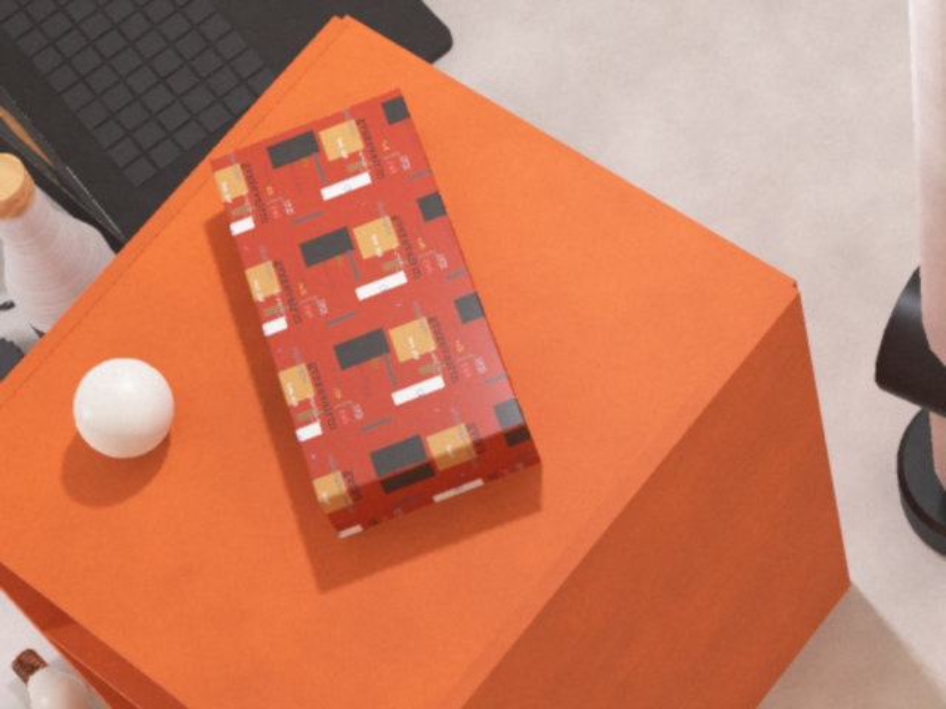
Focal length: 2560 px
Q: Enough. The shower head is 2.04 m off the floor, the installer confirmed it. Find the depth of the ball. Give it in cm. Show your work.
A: True span ≈ 4.2 cm
Opposite edges: (74, 408), (173, 408)
Span in the image = 173 - 74 = 99 px
Distance from the camera = focal length × true span / span in the image = 2560 × 4.2 / 99 = 108.6 cm
